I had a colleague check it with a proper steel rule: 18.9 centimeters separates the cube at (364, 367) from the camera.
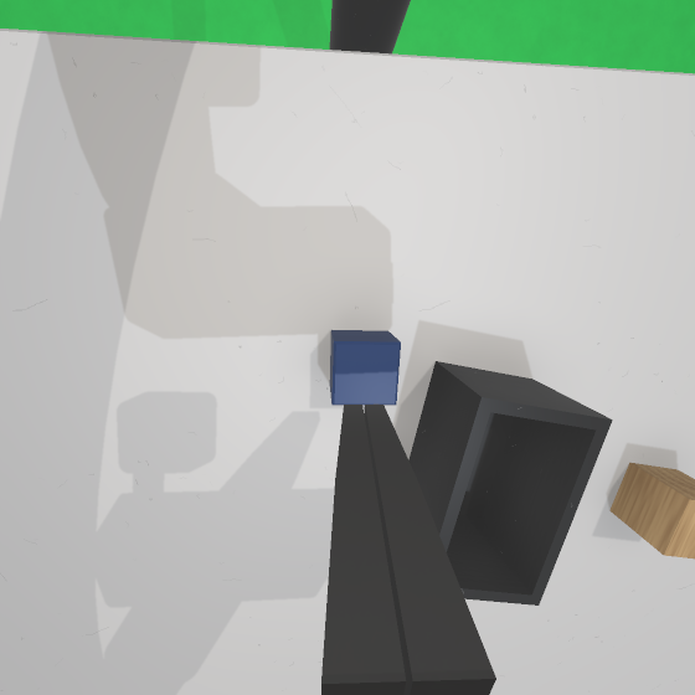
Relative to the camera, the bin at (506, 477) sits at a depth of 23.9 centimeters.
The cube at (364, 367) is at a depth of 18.9 centimeters.
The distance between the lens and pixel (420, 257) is 21.5 centimeters.
